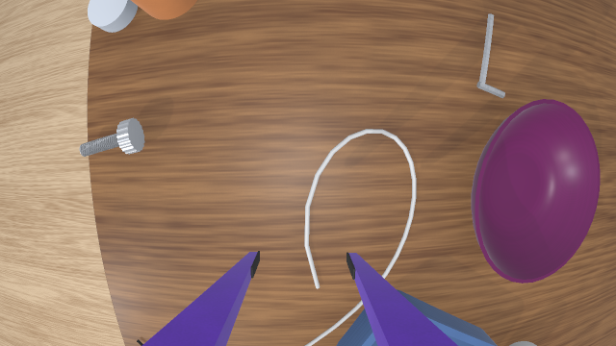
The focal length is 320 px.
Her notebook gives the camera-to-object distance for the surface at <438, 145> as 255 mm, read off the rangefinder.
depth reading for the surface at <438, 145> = 255 mm.
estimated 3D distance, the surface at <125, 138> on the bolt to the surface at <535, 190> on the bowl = 376 mm.
